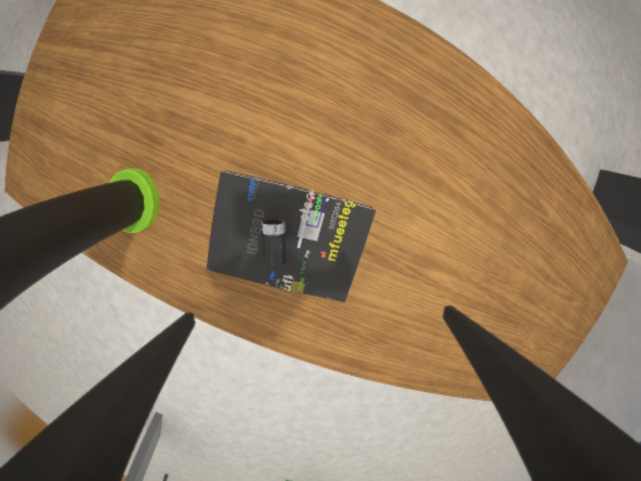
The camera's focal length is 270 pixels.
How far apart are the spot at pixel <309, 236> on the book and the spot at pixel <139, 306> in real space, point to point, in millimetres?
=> ~1176 mm
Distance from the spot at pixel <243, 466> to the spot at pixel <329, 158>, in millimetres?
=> ~2417 mm
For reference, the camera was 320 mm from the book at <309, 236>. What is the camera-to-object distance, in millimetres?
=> 320 mm
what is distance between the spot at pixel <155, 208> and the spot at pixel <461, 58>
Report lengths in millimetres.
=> ~461 mm
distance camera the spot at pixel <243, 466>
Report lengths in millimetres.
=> ~1563 mm
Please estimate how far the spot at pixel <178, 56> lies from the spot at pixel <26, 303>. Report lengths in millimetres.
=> ~2213 mm
